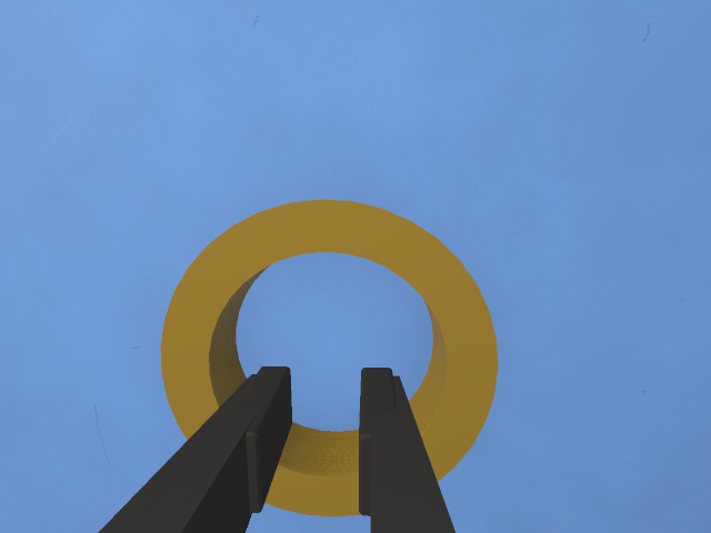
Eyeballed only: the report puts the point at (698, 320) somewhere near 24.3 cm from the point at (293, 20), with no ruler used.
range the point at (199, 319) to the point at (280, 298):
3.1 cm
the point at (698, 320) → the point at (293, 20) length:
18 cm
